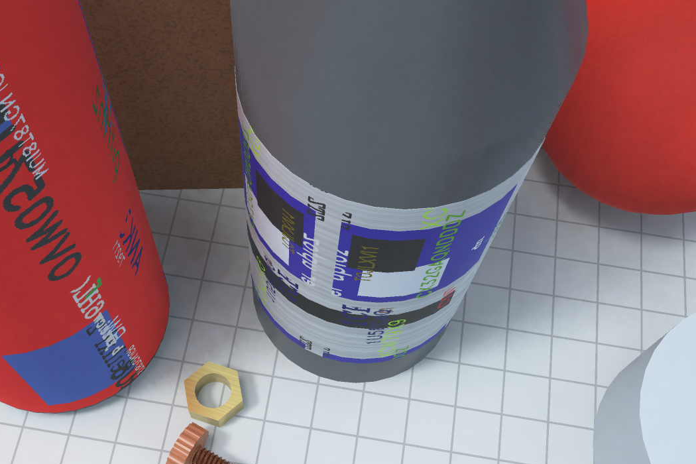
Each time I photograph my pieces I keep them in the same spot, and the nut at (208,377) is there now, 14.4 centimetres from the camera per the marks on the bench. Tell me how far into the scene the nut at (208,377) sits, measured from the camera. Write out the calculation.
Depth ~ 14.4 cm (your figure)
No estimate is needed, so the answer is 14.4 cm.
